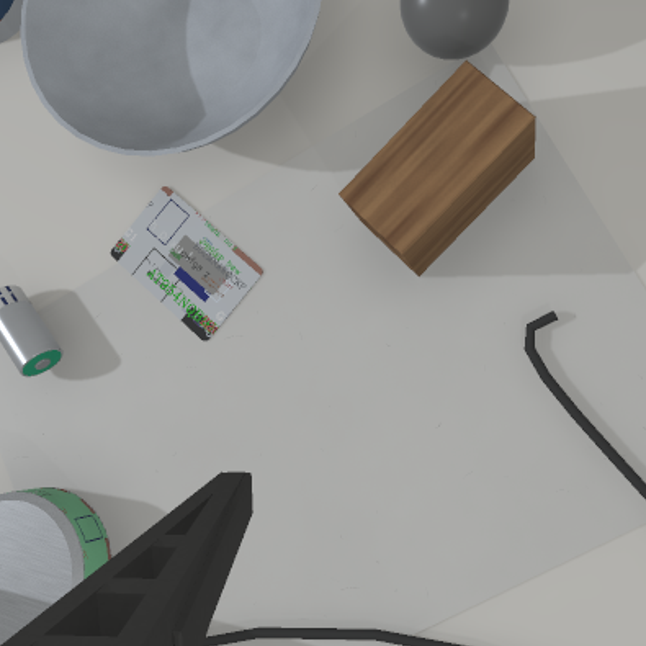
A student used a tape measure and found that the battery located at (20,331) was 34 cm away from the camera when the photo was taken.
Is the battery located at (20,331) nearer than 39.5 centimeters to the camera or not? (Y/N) Y
